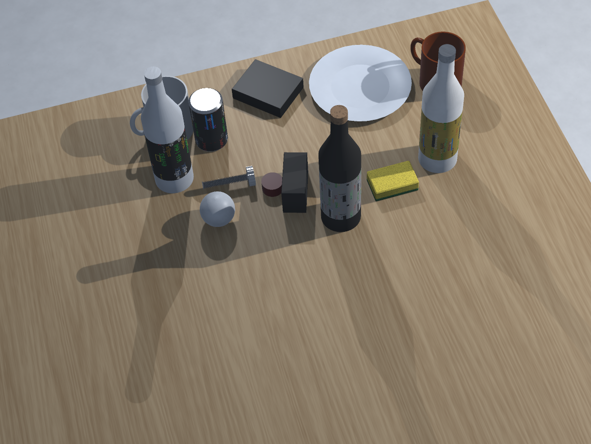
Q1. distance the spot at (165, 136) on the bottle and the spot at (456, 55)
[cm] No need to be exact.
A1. Roughly 64 cm in a straight line.

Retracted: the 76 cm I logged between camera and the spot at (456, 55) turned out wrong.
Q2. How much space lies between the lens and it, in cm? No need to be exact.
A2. Its depth is about 237 cm.

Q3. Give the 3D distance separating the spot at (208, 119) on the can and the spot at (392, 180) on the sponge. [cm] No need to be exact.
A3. roughly 37 cm

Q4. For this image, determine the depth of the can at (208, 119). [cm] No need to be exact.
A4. The depth is 224 cm.

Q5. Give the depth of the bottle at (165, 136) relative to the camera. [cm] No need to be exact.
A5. Around 213 cm.

